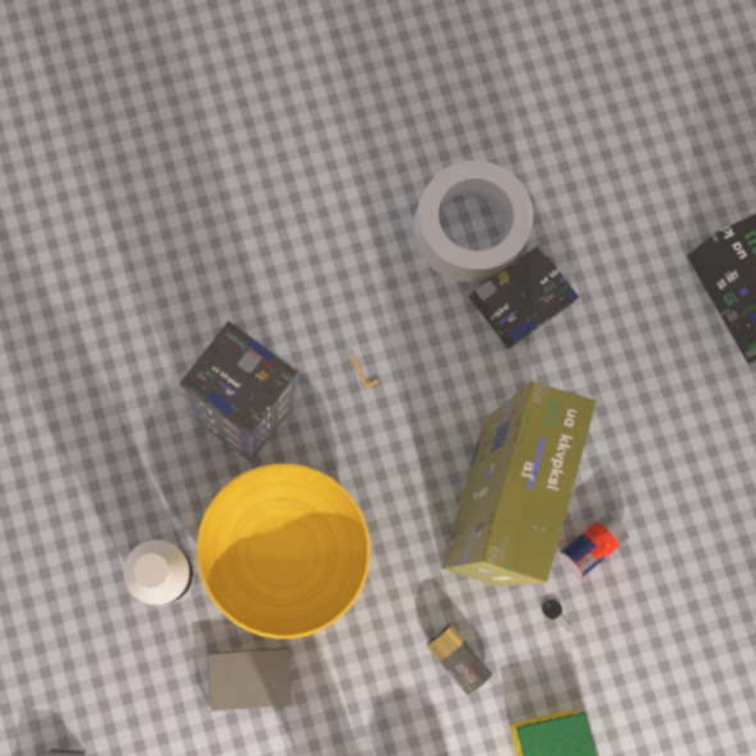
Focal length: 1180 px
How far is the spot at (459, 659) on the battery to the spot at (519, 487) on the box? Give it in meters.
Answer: Roughly 0.235m.
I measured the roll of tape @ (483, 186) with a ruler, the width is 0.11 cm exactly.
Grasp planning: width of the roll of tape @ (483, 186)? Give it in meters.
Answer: That 0.11 cm doesn't fit this picture. I'd estimate 0.111m.
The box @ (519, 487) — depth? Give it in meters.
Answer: Roughly 0.971m.
